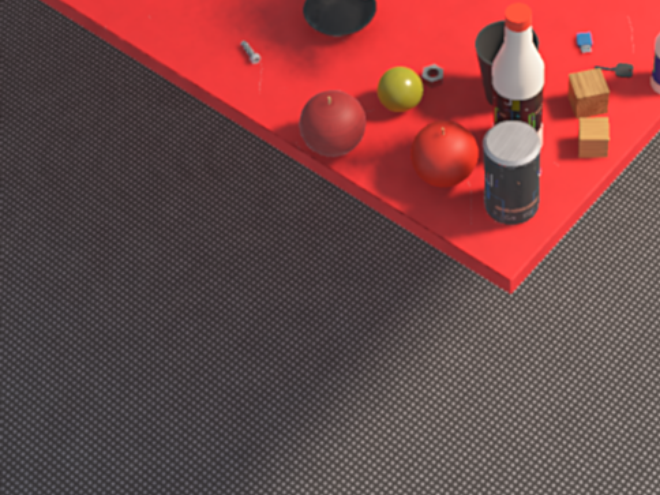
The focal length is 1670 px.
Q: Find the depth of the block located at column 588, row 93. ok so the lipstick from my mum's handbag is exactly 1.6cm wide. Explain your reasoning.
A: Actual size ~ 4.7 cm
Edges: (569, 97), (607, 90)
Size in pixels = sqrt((607 - 569)**2 + (97 - 90)**2) = 39 px
Depth = focal length * actual size / size in pixels = 1670 * 4.7 / 39 = 201.3 cm
